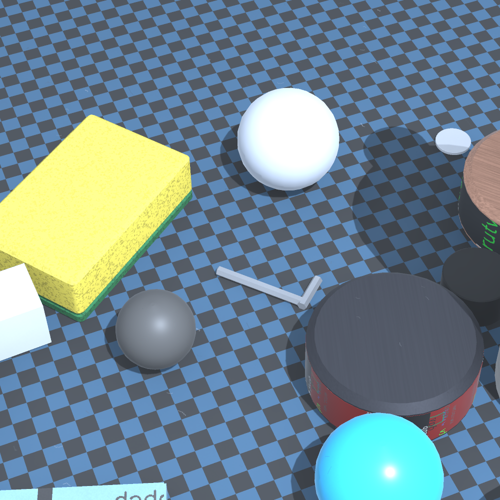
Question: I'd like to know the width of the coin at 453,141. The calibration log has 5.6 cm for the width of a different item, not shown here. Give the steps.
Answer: Distance from the camera ≈ 71.8 cm
Opposite edges: (435, 141), (470, 141)
Apparent span = 470 - 435 = 35 px
Focal length ≈ 1230 px
Physical span = distance from the camera × apparent span / focal length = 71.8 × 35 / 1230 = 2.0 cm
